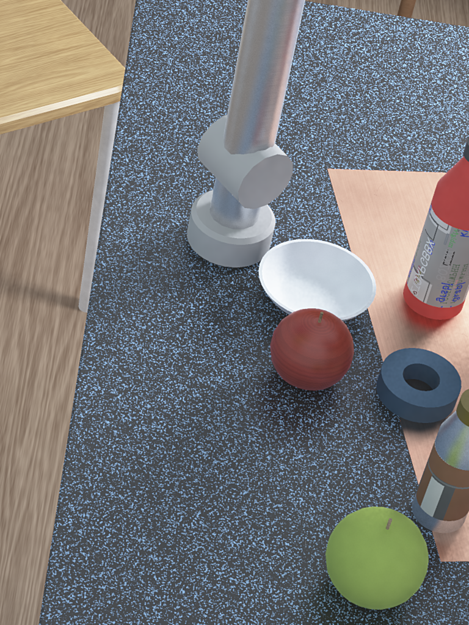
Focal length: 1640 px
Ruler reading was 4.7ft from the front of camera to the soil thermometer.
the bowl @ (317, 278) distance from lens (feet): 4.8
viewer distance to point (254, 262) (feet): 4.8
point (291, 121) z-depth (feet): 5.4
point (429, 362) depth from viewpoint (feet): 4.5
